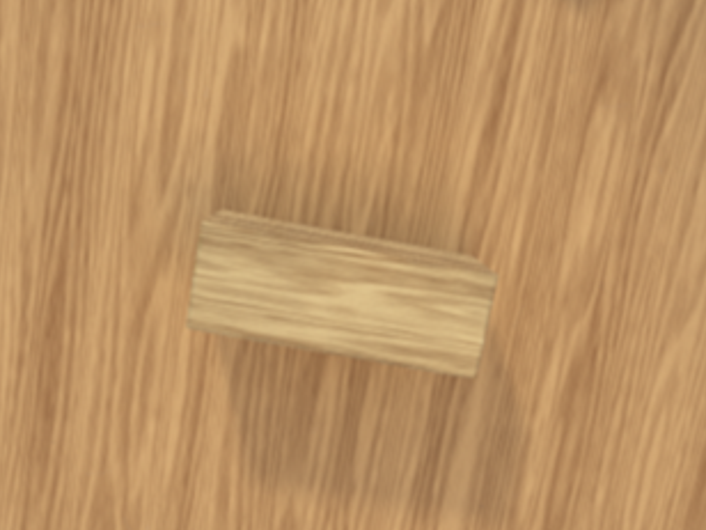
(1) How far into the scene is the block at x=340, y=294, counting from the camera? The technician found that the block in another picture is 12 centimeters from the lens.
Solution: 30 centimeters
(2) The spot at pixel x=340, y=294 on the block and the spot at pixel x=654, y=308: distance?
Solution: 14.3 centimeters
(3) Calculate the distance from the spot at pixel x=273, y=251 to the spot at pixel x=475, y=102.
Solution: 10.9 centimeters
